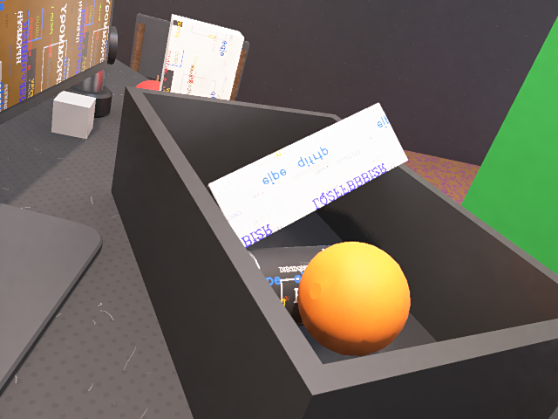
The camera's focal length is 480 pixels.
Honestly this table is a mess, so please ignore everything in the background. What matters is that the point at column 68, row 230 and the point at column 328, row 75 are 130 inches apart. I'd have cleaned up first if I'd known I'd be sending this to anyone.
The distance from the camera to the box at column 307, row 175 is 14.1 inches.
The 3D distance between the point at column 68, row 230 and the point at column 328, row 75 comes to 130 inches.
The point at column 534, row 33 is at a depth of 143.4 inches.
